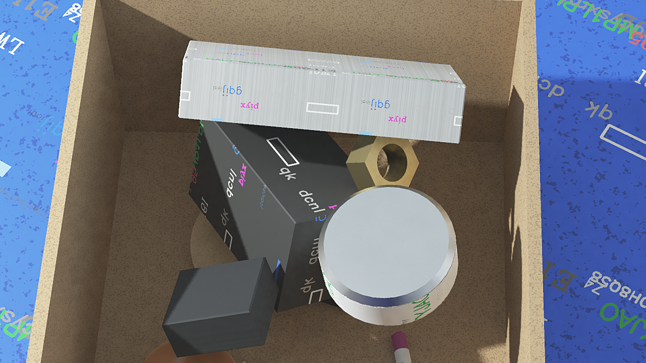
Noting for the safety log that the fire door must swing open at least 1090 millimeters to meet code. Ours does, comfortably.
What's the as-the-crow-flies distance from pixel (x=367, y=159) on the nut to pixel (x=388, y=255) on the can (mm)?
around 73 millimeters

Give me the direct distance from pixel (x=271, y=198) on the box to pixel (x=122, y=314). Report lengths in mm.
around 174 millimeters

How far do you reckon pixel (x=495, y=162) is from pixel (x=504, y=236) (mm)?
around 64 millimeters

